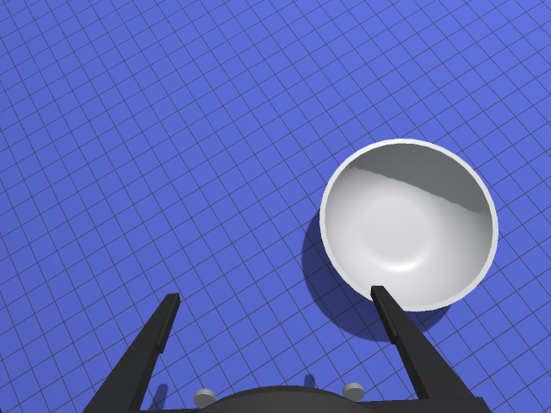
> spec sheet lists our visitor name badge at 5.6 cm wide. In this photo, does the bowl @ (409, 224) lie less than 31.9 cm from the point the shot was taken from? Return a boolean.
true
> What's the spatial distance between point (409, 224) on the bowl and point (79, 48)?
28.5 cm
